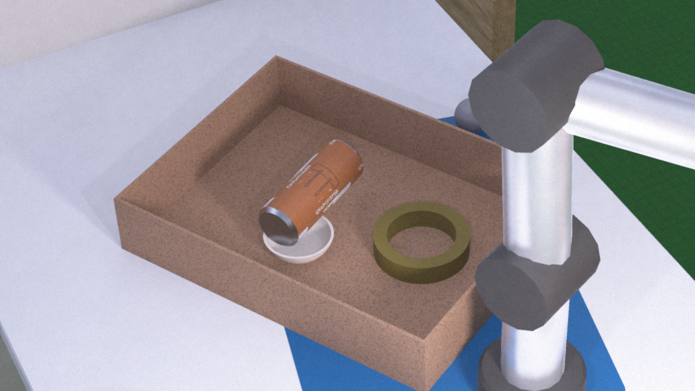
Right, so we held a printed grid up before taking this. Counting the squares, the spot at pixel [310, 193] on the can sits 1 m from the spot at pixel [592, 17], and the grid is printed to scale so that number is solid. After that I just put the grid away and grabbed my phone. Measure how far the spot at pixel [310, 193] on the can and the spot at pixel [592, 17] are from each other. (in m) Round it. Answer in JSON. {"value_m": 1}
